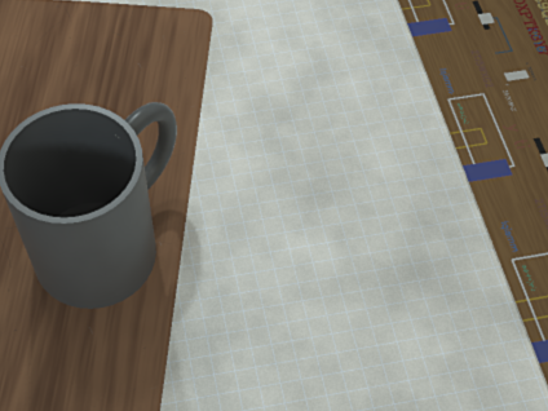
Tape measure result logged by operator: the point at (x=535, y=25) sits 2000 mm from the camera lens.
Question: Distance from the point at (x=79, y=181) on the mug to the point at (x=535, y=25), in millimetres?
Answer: 1664

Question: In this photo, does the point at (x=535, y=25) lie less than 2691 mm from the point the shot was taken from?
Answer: Yes.

